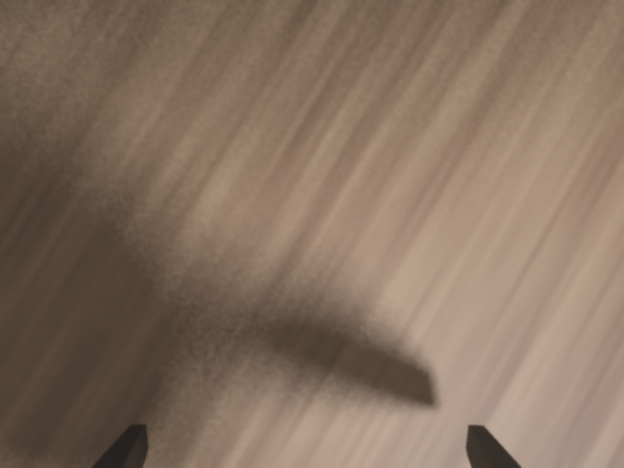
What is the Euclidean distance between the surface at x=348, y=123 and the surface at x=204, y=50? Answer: It comes to 45 mm.
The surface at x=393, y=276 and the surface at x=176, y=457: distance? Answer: Roughly 78 mm.
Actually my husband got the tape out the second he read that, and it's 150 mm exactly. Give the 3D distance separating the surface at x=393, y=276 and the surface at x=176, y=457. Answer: I get 150 mm.
